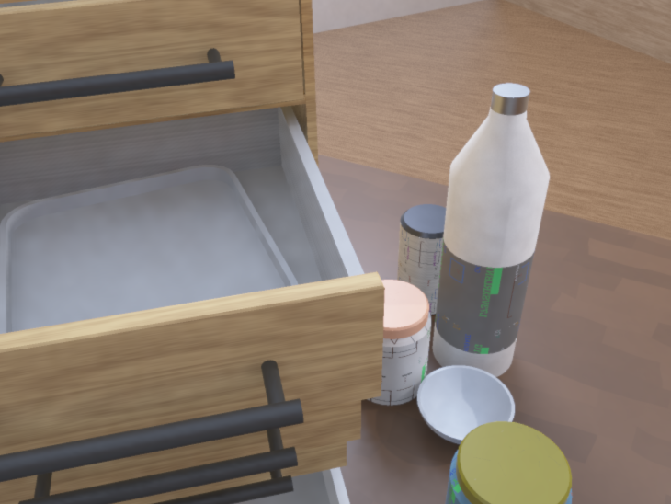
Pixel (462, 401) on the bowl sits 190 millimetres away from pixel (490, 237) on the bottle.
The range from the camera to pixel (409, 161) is 2746 millimetres.
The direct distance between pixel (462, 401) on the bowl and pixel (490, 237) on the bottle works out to 190 millimetres.
